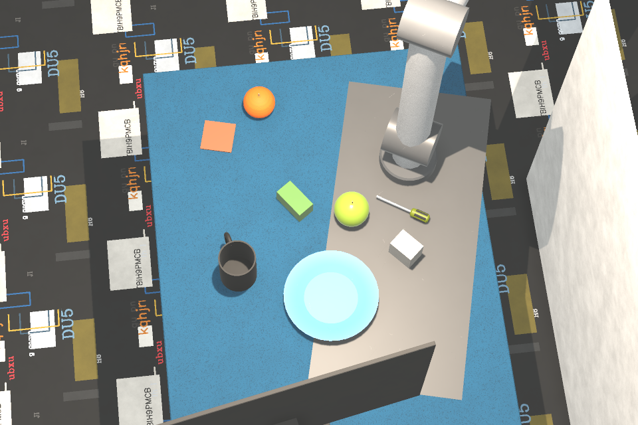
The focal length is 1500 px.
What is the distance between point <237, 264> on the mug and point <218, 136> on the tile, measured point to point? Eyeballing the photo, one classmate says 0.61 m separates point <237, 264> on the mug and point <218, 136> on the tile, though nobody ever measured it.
0.3 m.
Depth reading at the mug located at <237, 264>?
3.18 m.
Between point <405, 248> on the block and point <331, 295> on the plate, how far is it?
0.19 m.
